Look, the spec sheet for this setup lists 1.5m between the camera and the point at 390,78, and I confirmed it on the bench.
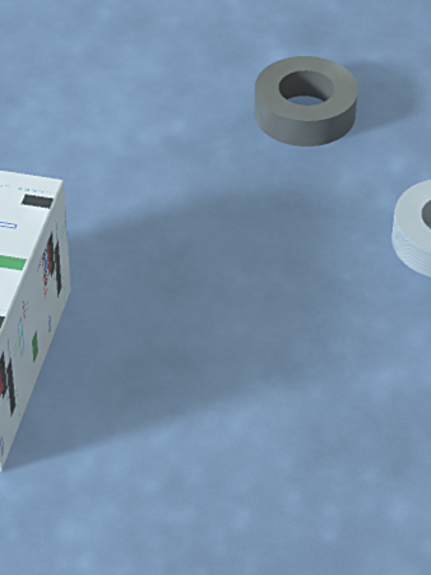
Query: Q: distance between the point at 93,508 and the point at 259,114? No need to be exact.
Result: 0.4m
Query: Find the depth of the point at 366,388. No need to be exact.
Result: 1.26m
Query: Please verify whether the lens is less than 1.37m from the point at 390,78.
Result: no
